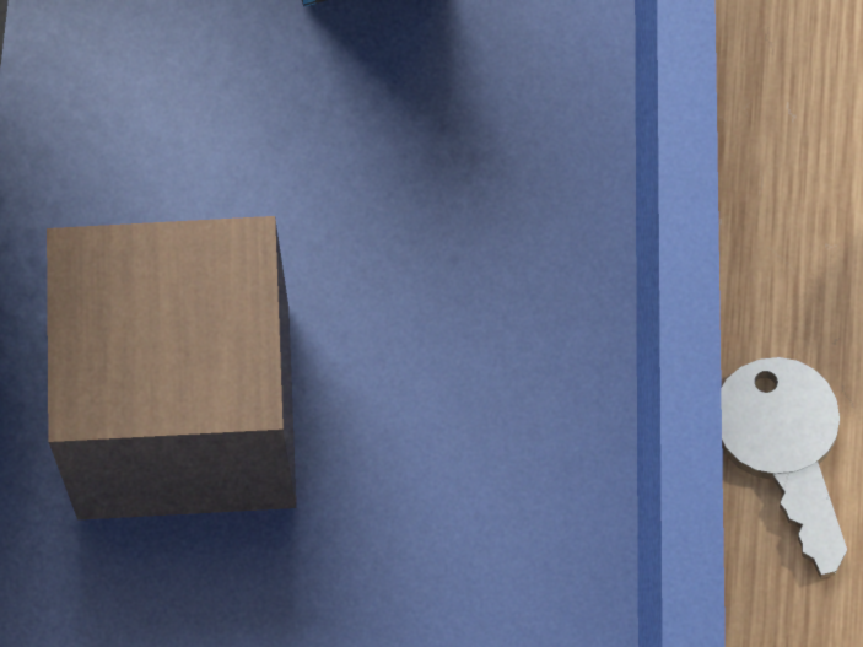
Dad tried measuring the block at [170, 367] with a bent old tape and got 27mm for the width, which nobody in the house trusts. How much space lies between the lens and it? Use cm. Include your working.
Real size ≈ 3.8 cm
Edge pixels: (48, 374), (290, 361)
Apparent size = √((290 − 48)² + (374 − 361)²) = 242 px
Focal length ≈ 3100 px
Distance = focal length × real size ÷ apparent size = 3100 × 3.8 ÷ 242 = 48.7 cm
